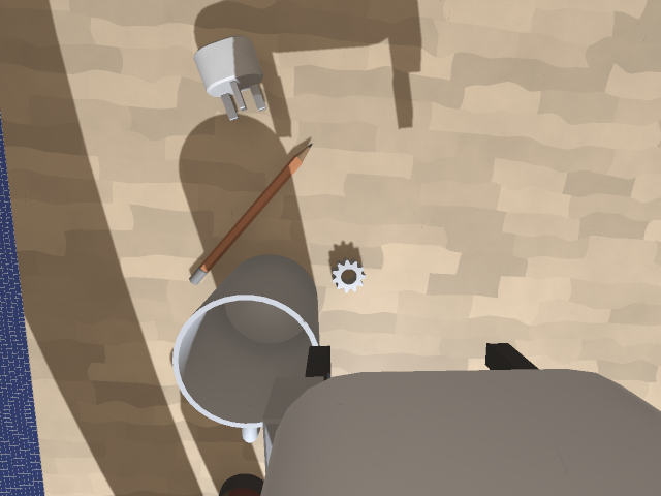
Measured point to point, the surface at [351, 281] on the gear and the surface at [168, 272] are 15 cm apart.
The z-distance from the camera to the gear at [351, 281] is 27 cm.
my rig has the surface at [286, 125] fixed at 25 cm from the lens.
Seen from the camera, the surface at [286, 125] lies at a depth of 25 cm.
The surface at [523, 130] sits 26 cm from the camera.
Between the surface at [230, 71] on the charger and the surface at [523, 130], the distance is 23 cm.
